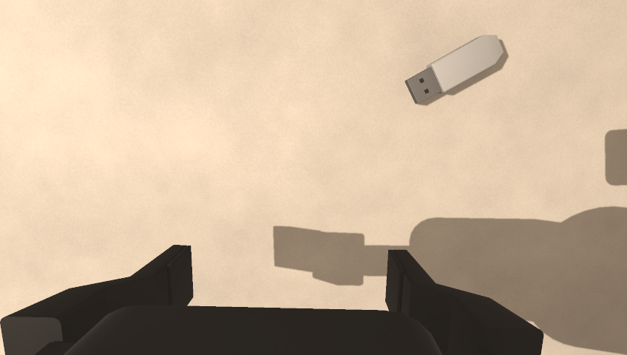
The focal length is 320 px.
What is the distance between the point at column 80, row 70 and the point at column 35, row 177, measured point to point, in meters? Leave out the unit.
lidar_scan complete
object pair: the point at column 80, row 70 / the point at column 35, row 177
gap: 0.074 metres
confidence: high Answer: 0.074
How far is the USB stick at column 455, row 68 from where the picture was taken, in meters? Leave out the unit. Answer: 0.186
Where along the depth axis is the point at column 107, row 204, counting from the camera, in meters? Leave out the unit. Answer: 0.208
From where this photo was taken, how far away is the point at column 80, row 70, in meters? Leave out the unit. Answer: 0.192
